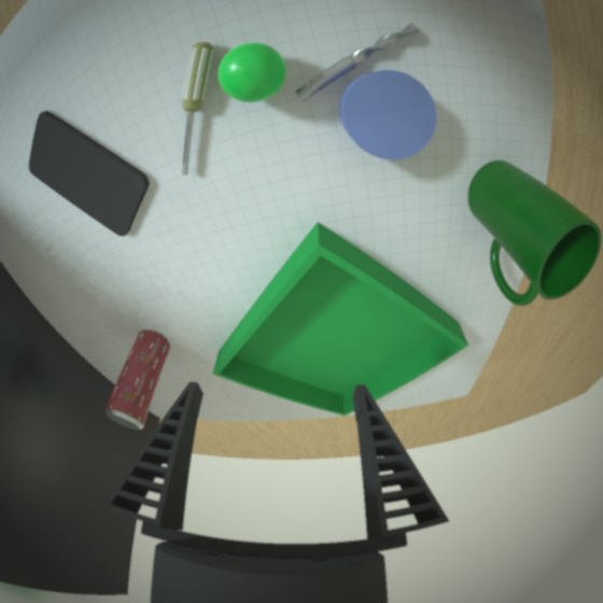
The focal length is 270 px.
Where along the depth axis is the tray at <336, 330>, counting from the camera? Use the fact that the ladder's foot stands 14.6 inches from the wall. 12.5 inches
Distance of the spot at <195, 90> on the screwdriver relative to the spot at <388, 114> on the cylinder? 5.1 inches
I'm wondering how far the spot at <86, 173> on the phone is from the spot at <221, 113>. 5.6 inches
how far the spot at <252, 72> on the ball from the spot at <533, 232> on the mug 7.5 inches
